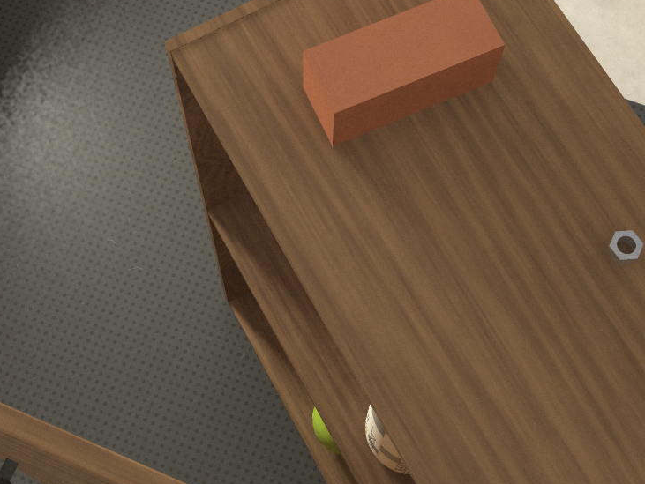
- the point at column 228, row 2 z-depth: 1.25 m.
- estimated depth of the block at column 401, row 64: 0.6 m.
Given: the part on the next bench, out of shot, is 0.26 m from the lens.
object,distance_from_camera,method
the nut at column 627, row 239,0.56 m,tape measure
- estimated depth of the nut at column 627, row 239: 0.56 m.
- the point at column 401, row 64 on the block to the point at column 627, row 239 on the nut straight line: 0.14 m.
